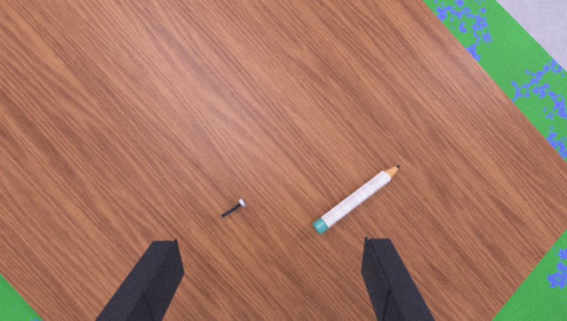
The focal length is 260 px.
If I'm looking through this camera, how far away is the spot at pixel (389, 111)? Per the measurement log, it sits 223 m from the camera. It looks closer to 223 mm, so I'd double-check that 223 m.
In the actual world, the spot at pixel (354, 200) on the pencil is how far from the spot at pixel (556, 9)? About 1823 mm
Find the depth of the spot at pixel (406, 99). About 226 mm
